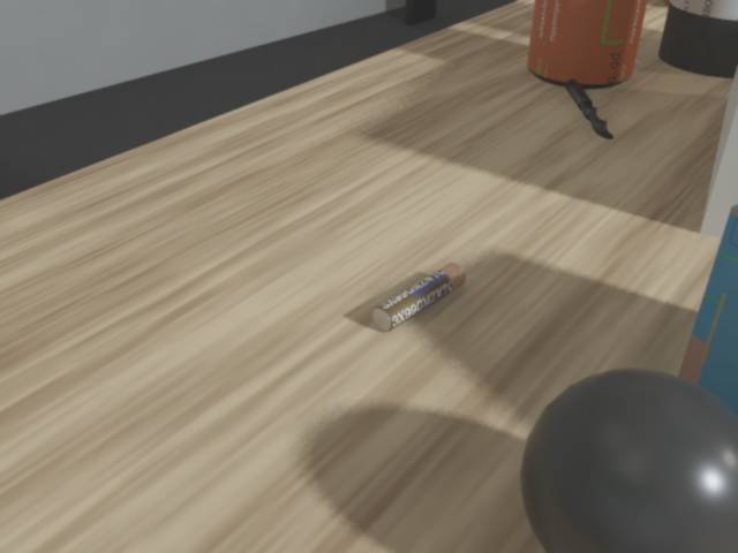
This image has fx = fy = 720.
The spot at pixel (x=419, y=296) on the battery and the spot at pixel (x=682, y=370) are 95 mm apart.
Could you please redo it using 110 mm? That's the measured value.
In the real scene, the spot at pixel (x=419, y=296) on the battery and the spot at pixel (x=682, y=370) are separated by 110 mm, point to point.
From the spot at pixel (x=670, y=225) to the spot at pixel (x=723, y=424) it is 231 mm.
